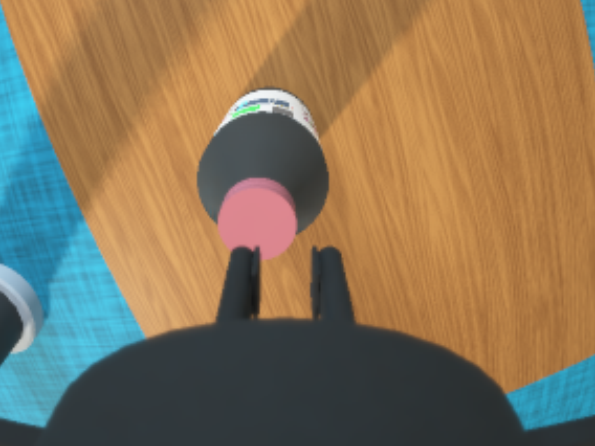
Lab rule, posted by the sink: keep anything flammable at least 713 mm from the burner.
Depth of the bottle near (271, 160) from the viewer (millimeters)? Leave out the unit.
200
